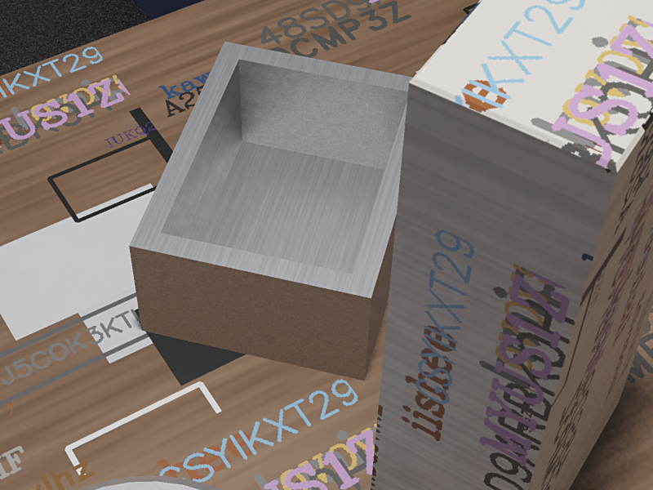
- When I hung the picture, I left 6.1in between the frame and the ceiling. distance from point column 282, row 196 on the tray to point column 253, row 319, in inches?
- 2.6in
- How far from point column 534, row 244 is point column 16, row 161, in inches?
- 10.3in
